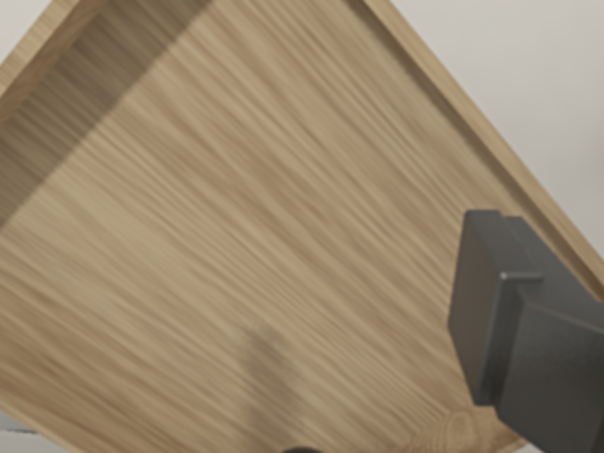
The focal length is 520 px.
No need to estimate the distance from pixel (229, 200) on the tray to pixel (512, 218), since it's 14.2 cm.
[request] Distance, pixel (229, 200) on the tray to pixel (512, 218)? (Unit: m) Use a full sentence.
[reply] Taking depth into account, pixel (229, 200) on the tray and pixel (512, 218) are 0.142 m apart.
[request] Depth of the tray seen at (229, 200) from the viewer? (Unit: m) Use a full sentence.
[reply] The scene depth at the tray seen at (229, 200) is 0.215 m.
